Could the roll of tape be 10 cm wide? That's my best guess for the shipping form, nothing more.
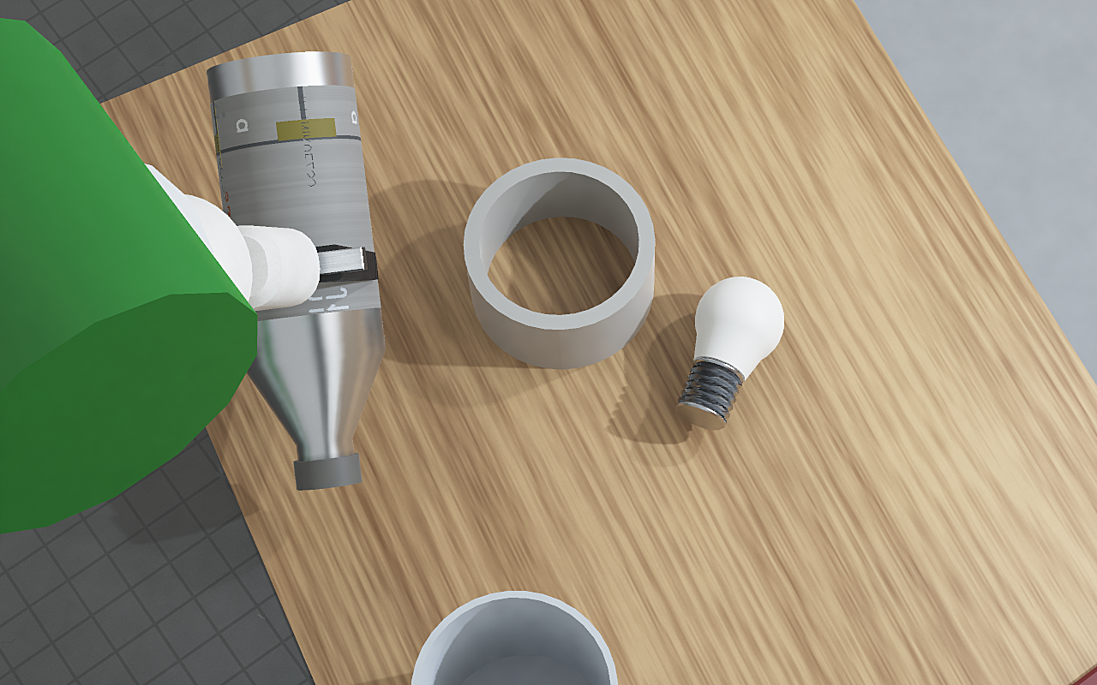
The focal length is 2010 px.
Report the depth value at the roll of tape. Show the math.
Real size ≈ 8.9 cm
Opposite edges: (465, 263), (654, 263)
Size in the image = 654 - 465 = 189 px
Distance from the camera = focal length × real size / size in the image = 2010 × 8.9 / 189 = 94.7 cm
